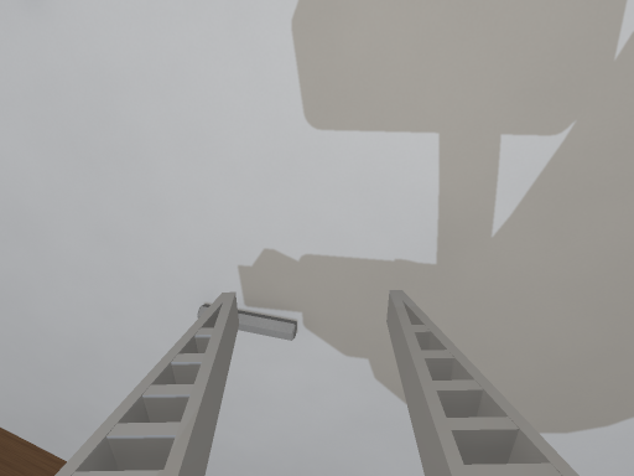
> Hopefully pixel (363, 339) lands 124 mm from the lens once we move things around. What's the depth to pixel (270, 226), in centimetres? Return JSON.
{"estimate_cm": 14.4}
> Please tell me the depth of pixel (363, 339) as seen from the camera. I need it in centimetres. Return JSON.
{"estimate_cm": 16.6}
